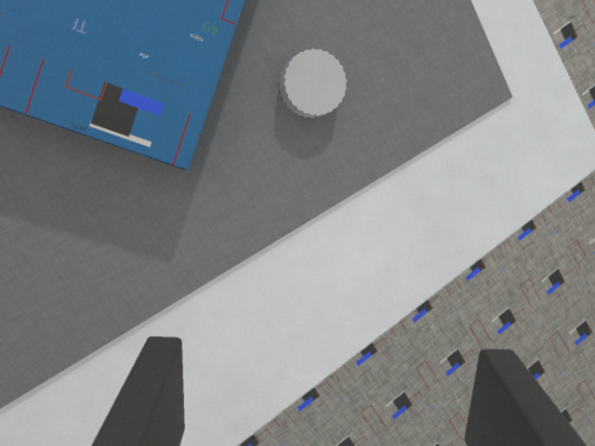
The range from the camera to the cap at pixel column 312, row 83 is 11.3 inches.
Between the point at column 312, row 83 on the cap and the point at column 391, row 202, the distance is 3.6 inches.
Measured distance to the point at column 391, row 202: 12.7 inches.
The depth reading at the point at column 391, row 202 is 12.7 inches.
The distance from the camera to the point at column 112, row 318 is 11 inches.
